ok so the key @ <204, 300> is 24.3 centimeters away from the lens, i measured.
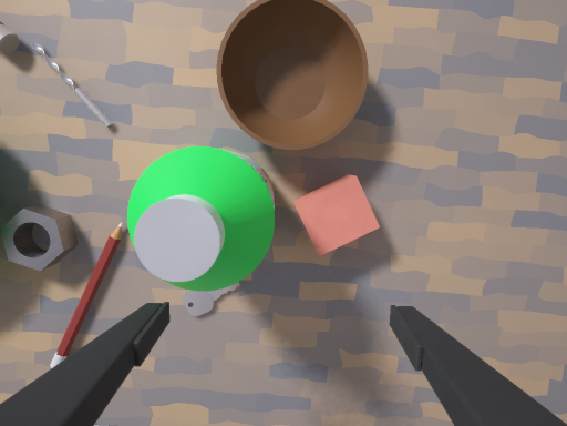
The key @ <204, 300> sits 24.3 centimeters from the camera.
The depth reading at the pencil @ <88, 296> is 23.7 centimeters.
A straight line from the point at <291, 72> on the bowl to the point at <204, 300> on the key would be 14.9 centimeters long.
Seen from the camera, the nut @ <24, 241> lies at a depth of 23 centimeters.
